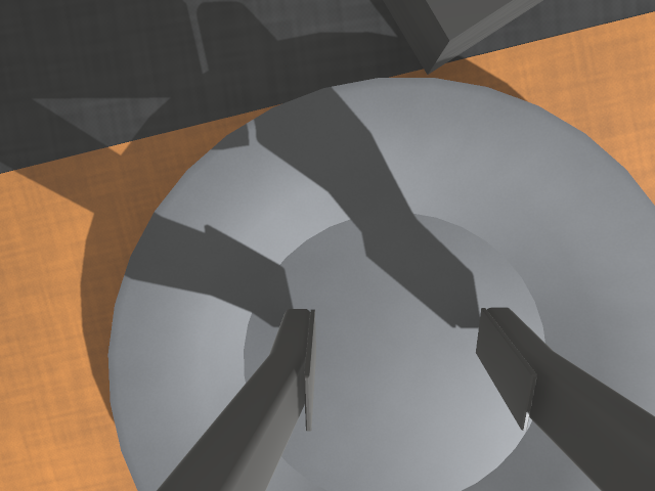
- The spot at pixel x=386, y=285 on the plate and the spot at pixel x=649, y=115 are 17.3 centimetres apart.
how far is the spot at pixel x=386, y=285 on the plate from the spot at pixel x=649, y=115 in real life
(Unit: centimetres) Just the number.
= 17.3
